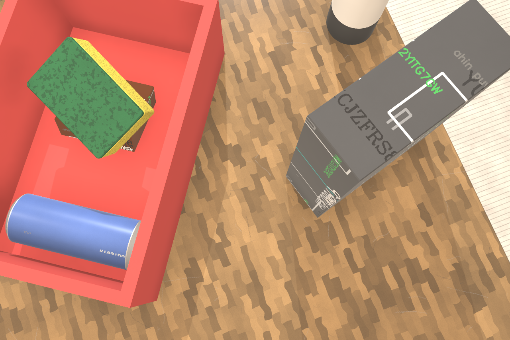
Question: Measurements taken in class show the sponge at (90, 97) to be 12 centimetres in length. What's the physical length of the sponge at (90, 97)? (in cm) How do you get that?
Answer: Real size = 12.0 cm (as stated)
No estimate is needed, so the answer is 12.0 cm.
